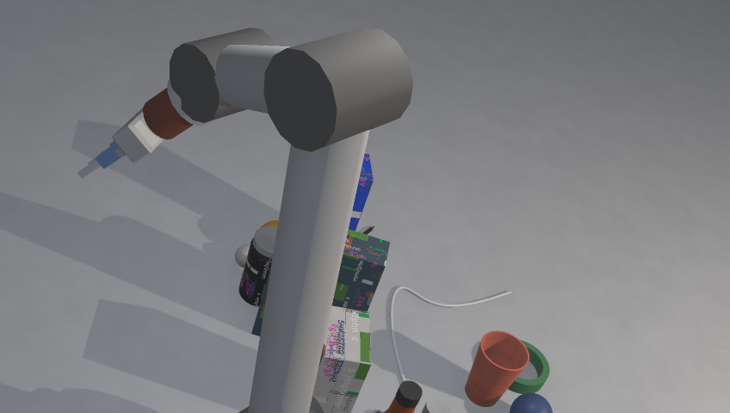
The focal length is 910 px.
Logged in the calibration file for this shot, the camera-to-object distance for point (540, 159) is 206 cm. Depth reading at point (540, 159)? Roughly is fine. 206 cm
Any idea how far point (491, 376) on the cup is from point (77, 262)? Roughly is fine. 68 cm
